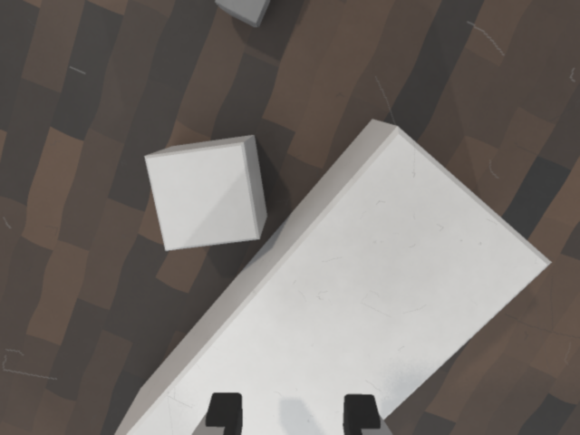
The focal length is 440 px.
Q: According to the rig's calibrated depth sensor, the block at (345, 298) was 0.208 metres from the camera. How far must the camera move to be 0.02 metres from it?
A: 0.188 metres
